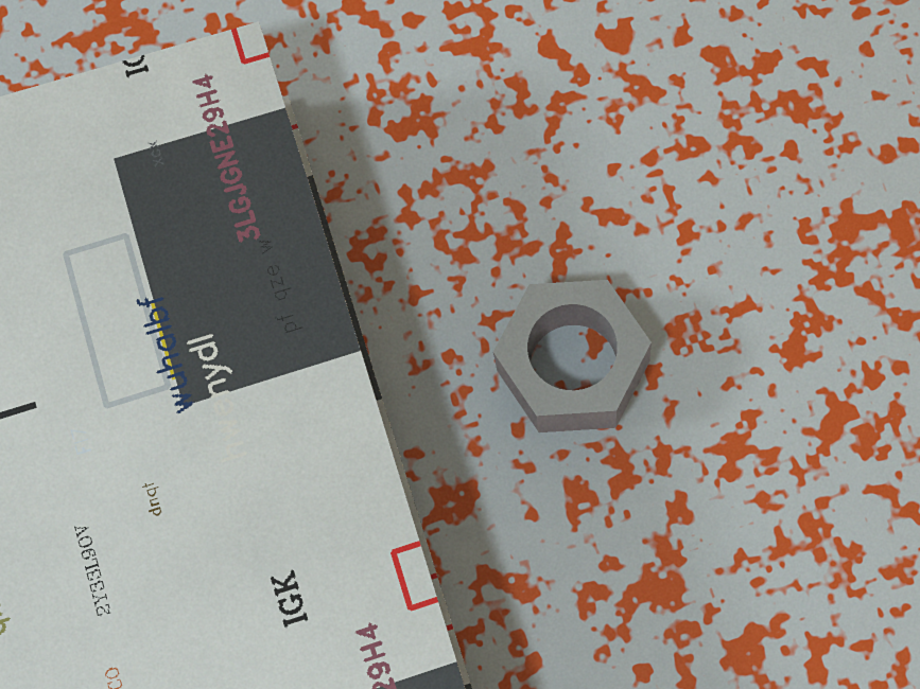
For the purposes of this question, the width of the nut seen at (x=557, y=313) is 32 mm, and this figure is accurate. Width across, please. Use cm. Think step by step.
Real size = 3.2 cm (from the question)
No estimate is needed, so the answer is 3.2 cm.
